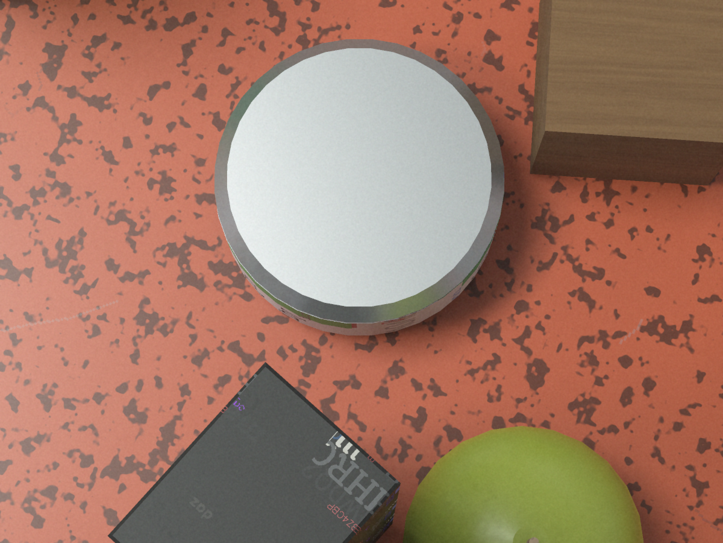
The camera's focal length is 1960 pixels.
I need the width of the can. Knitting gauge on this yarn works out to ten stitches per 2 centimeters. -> about 8.4 centimeters
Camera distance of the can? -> about 56.9 centimeters
